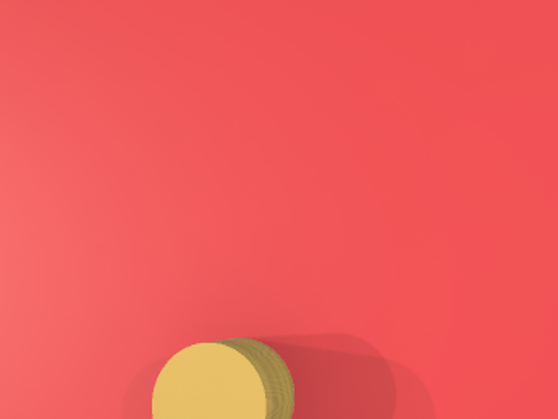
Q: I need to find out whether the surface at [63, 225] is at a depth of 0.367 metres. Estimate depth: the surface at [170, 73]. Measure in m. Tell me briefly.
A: The surface at [170, 73] sits 0.267 metres from the camera.
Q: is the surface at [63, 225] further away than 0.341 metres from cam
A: no
